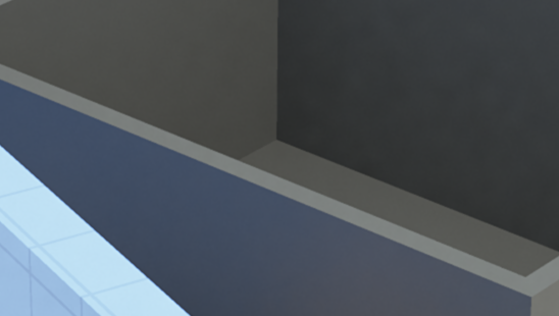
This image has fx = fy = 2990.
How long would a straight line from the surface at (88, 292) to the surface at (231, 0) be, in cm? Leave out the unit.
93

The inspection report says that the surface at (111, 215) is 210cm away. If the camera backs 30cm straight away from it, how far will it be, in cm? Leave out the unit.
240

